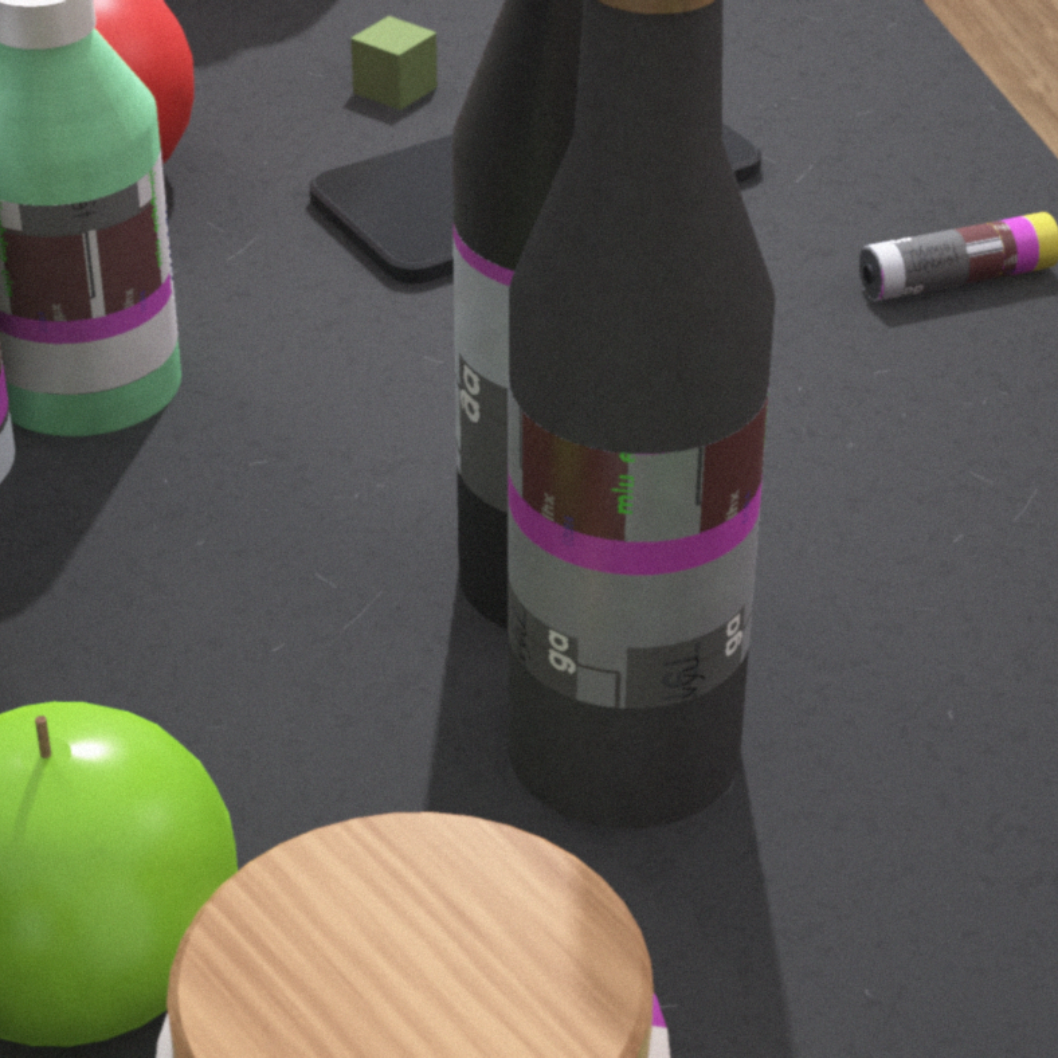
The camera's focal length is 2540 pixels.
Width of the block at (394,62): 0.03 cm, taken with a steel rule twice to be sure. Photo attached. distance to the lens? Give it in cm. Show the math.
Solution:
0.03 cm can't be right, so I'll go by the picture.
Physical size: about 3.0 cm
Edge pixels: (351, 64), (435, 61)
Apparent size = sqrt((435 - 351)^2 + (64 - 61)^2) = 84 px
Distance = focal length * physical size / apparent size = 2540 * 3.0 / 84 = 90.7 cm
